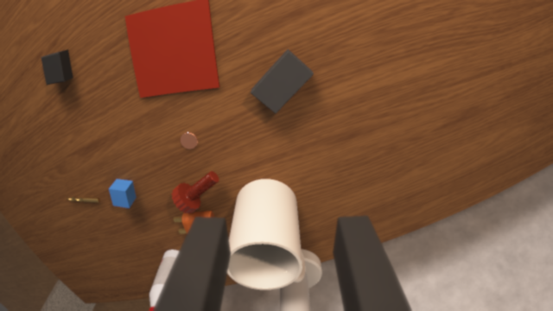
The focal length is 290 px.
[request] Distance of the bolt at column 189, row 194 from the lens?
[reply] 33.8 cm
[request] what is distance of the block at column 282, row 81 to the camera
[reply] 27.9 cm
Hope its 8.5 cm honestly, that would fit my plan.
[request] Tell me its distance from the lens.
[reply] 27.9 cm
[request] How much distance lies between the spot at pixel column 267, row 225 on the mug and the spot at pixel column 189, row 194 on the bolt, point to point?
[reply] 11.5 cm
